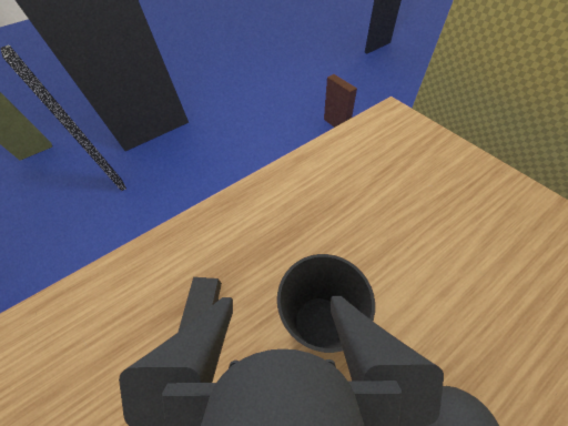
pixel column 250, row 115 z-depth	1.864 m
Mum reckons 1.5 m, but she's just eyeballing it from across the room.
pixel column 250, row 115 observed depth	1.864 m
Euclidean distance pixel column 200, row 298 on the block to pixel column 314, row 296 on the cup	0.135 m
